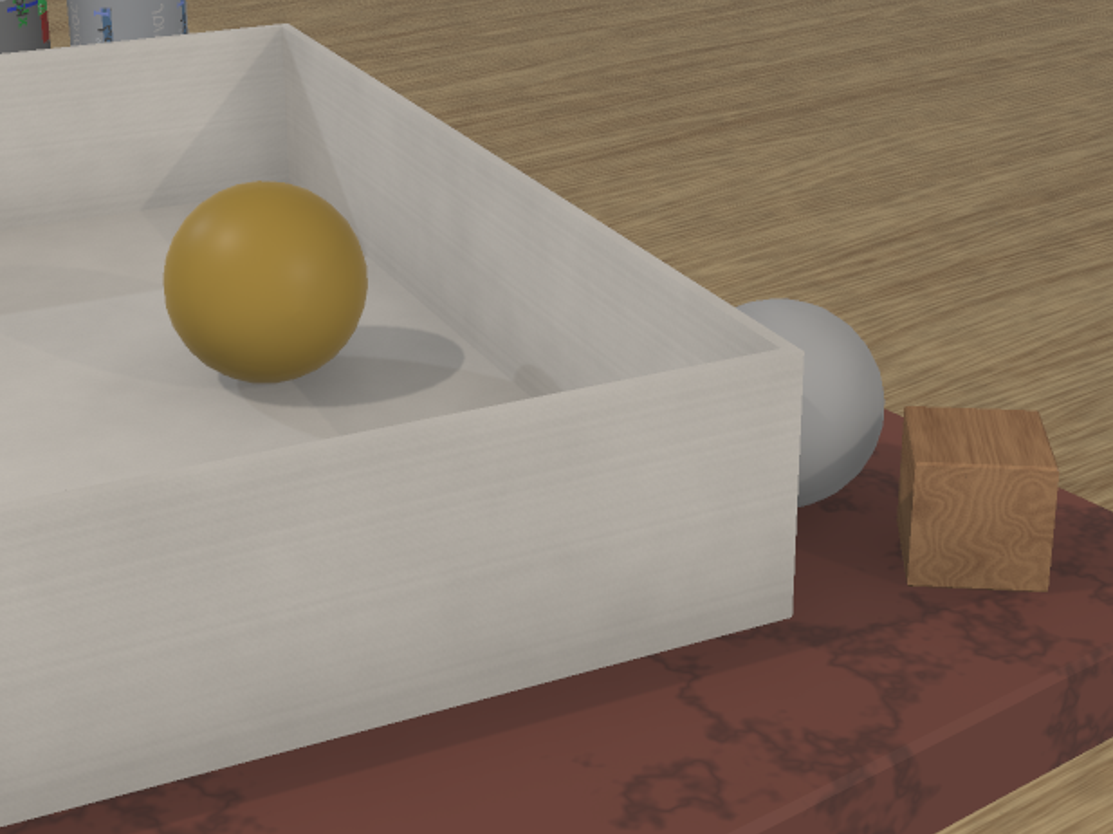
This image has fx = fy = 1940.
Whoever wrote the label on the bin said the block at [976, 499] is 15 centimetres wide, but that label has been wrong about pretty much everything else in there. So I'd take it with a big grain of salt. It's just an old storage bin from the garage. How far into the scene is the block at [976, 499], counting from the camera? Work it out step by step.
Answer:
Real span ≈ 4.1 cm
Edges: (900, 495), (1056, 502)
Apparent span = sqrt((1056 - 900)^2 + (502 - 495)^2) = 156 px
Distance = focal length * real span / apparent span = 1940 * 4.1 / 156 = 51.0 cm
